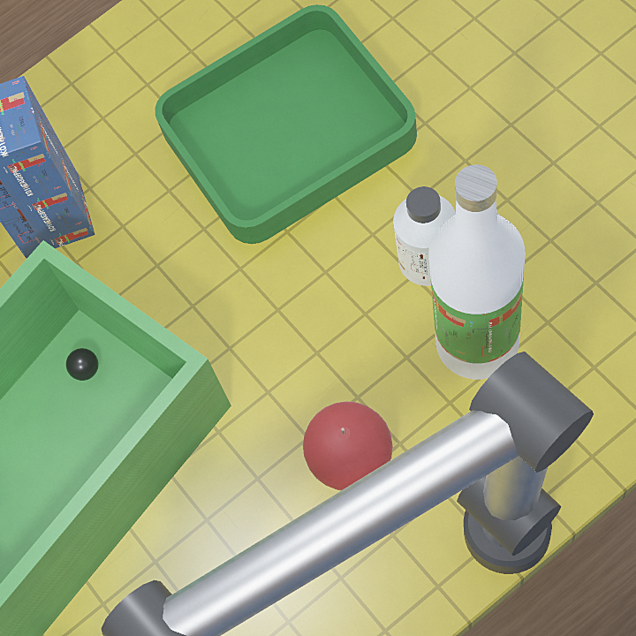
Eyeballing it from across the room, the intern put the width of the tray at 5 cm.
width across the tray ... 22 cm.
